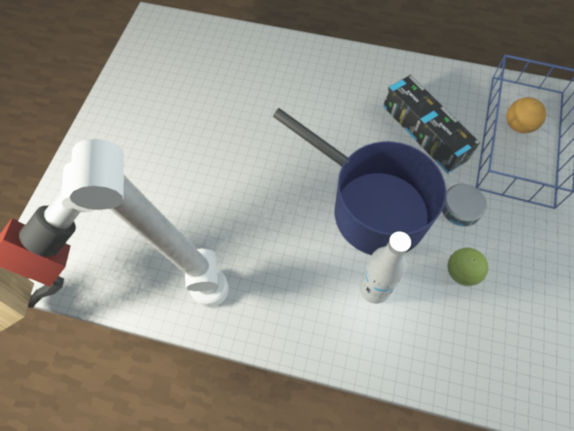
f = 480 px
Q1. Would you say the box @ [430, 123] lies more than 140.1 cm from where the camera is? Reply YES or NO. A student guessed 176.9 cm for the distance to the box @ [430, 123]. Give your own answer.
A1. NO.

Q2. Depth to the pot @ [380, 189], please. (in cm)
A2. 100.7 cm.

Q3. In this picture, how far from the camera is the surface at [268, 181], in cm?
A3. 102.2 cm.

